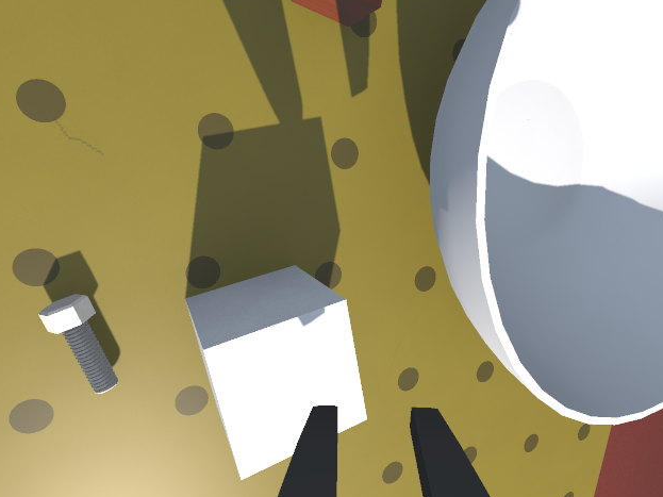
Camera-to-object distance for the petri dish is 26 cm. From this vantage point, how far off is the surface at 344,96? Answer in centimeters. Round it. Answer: 17
